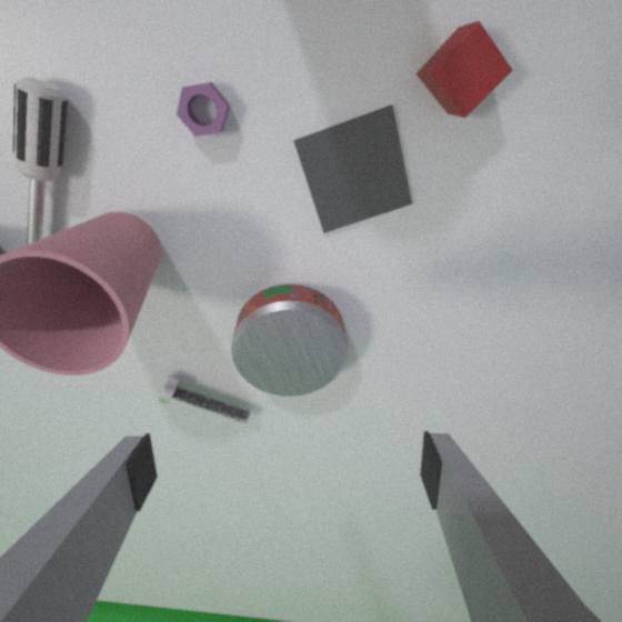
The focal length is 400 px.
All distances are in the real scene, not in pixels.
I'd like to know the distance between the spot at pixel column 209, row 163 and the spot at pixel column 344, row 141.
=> That's roughly 3.4 inches.
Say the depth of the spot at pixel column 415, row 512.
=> The spot at pixel column 415, row 512 sits about 17.6 inches away.
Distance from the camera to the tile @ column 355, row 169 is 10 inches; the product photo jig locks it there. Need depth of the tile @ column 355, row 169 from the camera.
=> It's 10 inches.
